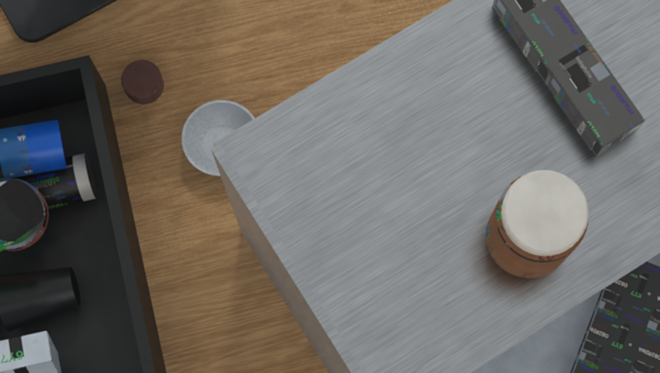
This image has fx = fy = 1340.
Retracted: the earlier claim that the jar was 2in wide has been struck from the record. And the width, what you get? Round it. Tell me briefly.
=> Width-wise, the jar comes in at 3in.
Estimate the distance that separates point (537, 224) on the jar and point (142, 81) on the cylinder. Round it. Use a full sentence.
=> In the real scene, point (537, 224) on the jar and point (142, 81) on the cylinder are separated by 28in, point to point.
